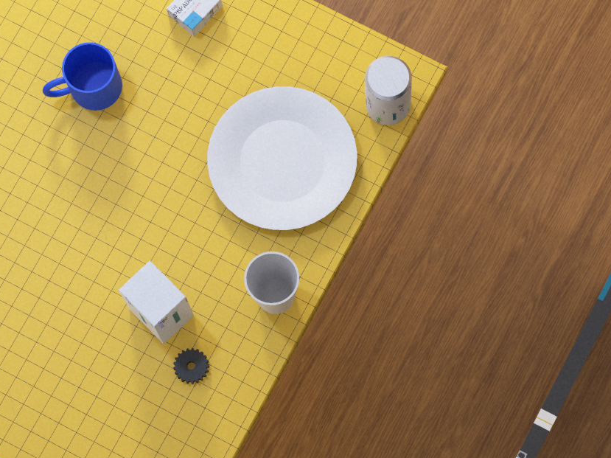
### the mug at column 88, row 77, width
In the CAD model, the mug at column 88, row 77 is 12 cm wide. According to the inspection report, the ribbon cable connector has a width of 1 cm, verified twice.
12 cm

